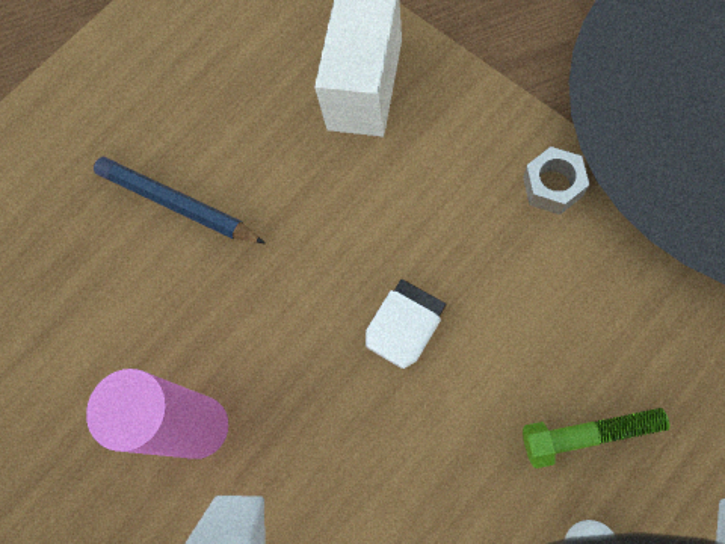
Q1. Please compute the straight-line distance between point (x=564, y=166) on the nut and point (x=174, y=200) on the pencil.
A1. 7.5 inches

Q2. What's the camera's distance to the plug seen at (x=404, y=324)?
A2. 12 inches

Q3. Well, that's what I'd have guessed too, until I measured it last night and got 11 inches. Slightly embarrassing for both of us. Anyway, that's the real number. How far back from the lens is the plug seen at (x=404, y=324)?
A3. 11 inches

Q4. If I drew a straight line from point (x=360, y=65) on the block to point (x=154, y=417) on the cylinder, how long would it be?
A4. 6.4 inches

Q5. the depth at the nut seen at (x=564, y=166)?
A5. 11.6 inches

